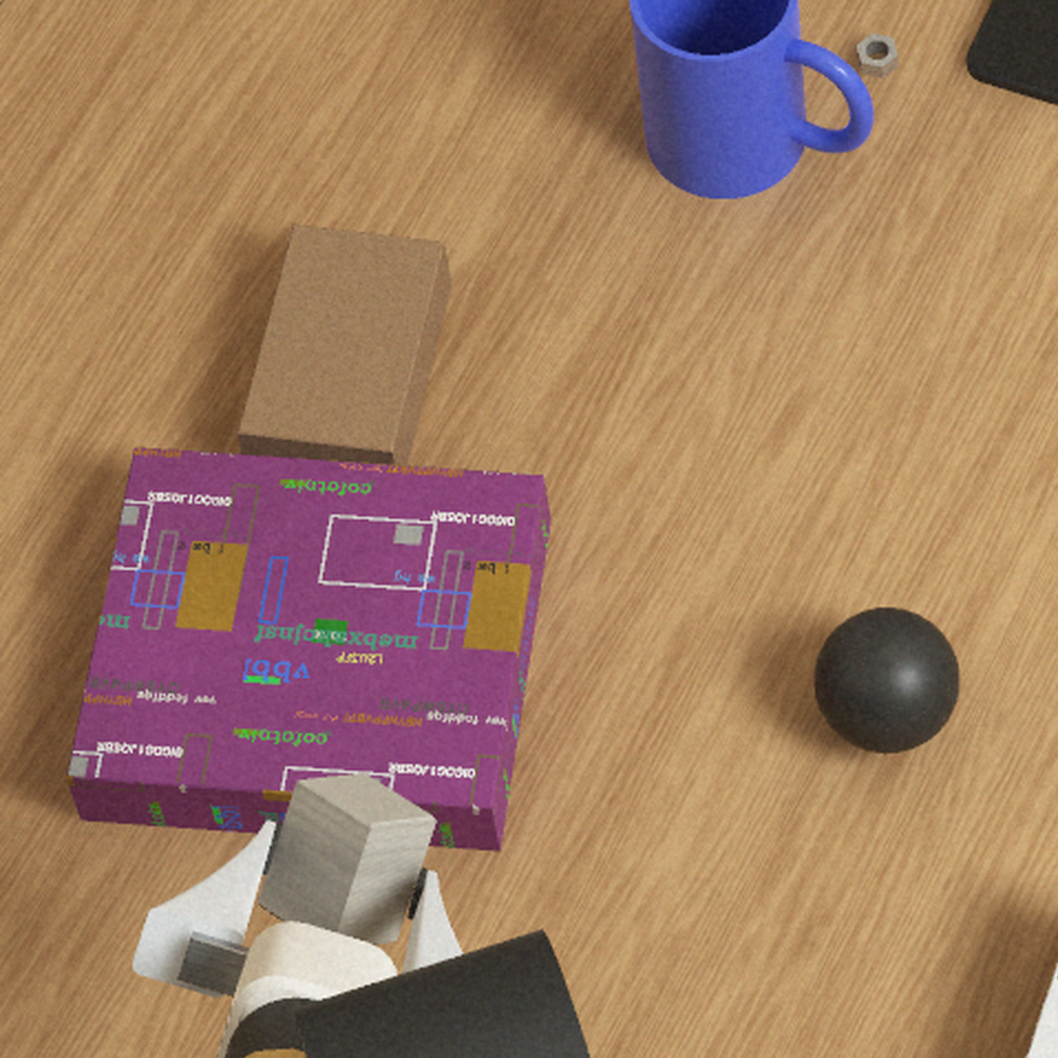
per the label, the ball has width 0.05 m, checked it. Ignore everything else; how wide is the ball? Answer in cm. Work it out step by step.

Actual span ≈ 5.0 cm, as given
No estimate is needed, so the answer is 5.0 cm.
